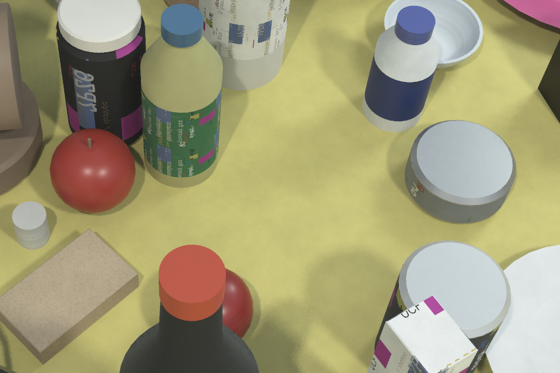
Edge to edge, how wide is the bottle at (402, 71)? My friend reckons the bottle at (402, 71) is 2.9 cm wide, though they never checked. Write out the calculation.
Distance ≈ 84.1 cm
Opposite edges: (372, 59), (432, 77)
Size in pixels = sqrt((432 - 372)^2 + (77 - 59)^2) = 63 px
Focal length ≈ 1040 px
Real size = distance * size in pixels / focal length = 84.1 * 63 / 1040 = 5.1 cm
